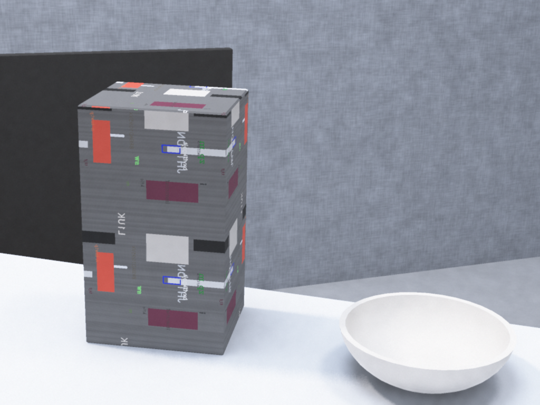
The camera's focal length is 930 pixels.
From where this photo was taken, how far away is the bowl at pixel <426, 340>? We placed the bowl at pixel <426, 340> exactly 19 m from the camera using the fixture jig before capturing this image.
About 18.7 inches, going by the photo. Is 19 m a typo?
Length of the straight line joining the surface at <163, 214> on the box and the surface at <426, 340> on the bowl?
approx. 5.9 inches
